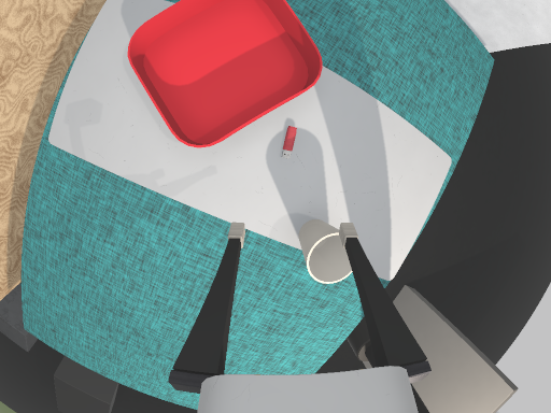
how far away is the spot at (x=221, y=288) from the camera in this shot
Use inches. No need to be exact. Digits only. 5
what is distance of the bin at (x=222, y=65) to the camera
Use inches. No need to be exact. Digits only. 13
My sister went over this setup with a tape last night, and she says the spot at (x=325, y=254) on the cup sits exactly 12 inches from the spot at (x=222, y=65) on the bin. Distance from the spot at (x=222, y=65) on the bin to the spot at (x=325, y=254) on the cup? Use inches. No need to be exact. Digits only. 12
